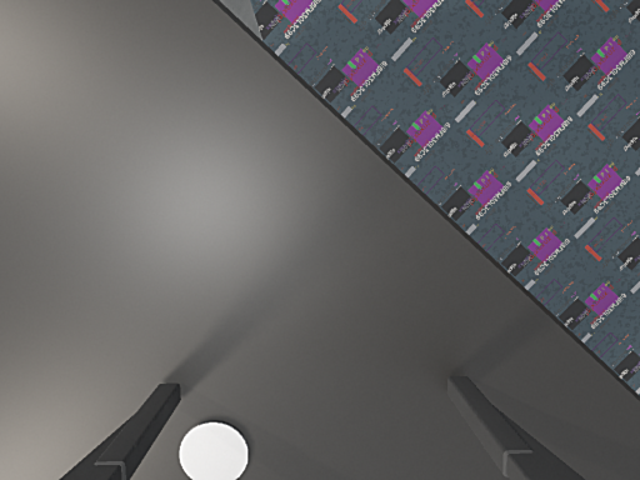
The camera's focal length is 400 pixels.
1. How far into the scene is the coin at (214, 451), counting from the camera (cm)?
Roughly 14.6 centimeters.
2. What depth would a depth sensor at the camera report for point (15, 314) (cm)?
14.1 centimeters.
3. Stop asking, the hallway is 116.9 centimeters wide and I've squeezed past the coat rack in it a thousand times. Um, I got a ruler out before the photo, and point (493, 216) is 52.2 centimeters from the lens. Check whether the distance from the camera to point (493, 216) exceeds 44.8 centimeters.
yes
